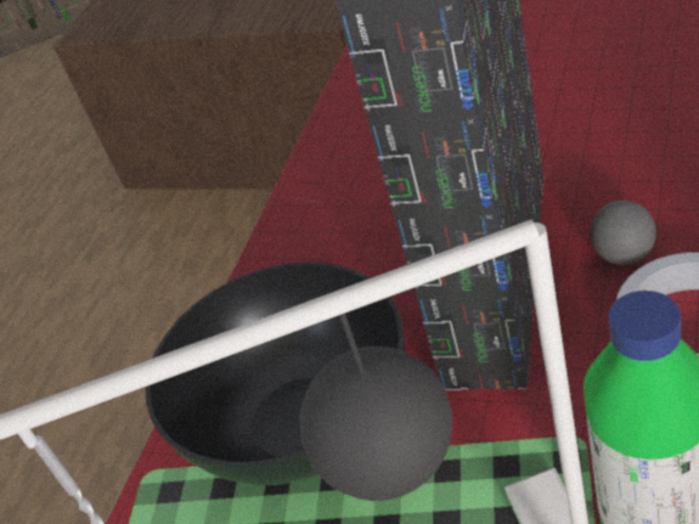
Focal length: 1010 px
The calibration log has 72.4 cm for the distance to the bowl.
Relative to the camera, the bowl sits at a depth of 72.4 cm.
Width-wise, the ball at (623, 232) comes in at 4.4 cm.
